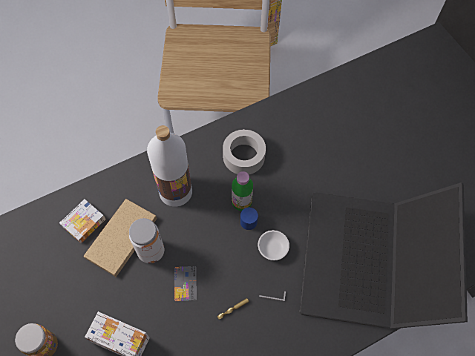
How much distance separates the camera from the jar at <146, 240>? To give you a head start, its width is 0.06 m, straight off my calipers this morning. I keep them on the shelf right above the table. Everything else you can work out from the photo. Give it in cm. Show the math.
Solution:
True size ≈ 6.0 cm (from the question)
Edge pixels: (133, 247), (159, 234)
Size in pixels = √((159 − 133)² + (247 − 234)²) = 29 px
Focal length ≈ 550 px
Distance = focal length × true size / size in pixels = 550 × 6.0 / 29 = 113.8 cm
